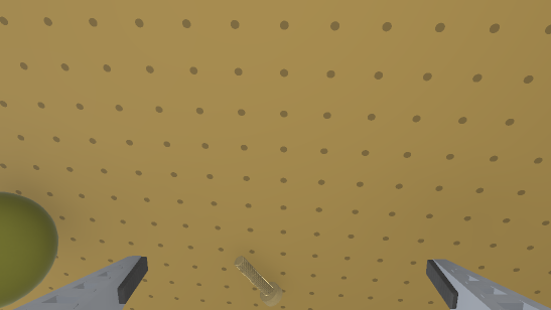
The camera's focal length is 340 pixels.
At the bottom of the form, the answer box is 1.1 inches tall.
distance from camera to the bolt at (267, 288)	5.9 inches
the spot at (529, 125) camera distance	4 inches
